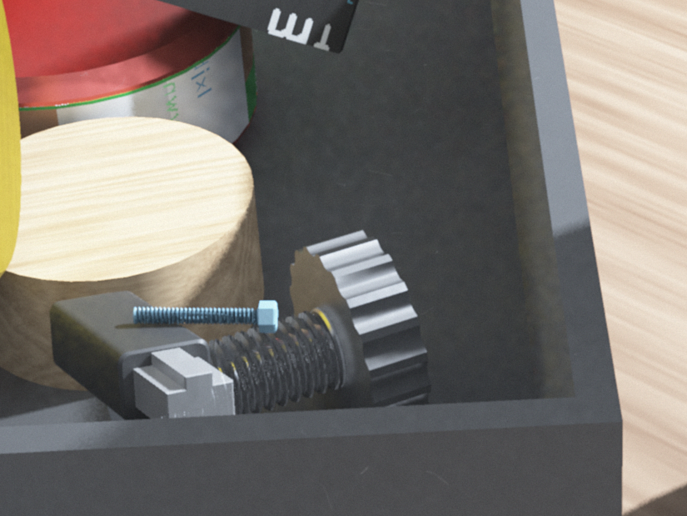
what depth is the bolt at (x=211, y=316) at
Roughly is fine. 15 in.
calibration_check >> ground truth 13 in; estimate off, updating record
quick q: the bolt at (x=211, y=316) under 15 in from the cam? Yes.
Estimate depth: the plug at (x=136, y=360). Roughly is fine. 13 in.
